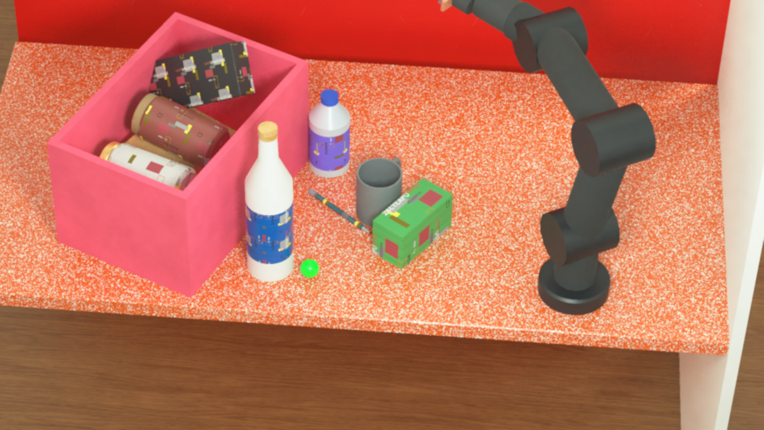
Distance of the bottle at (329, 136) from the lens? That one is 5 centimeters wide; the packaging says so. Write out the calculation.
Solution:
Physical span = 5.0 cm (given)
Opposite edges: (309, 133), (349, 133)
Span in the image = 349 − 309 = 40 px
Focal length ≈ 2310 px
Distance = focal length × physical span / span in the image = 2310 × 5.0 / 40 = 288.8 cm
